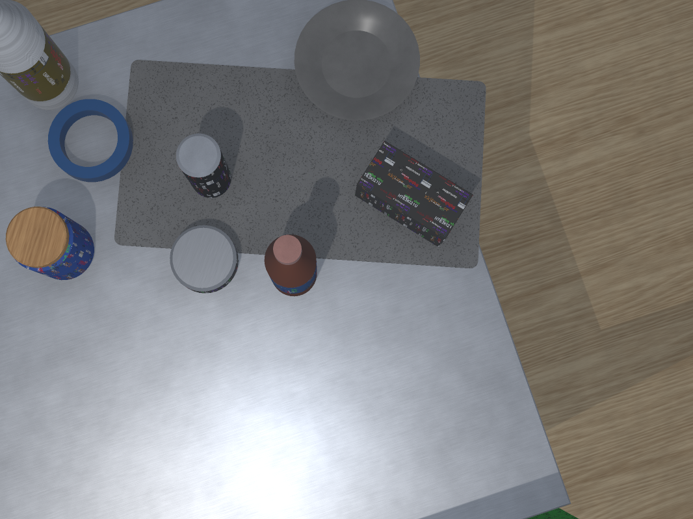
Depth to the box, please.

I'd estimate 113.3cm.

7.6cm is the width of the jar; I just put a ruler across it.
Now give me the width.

7.6cm wide.

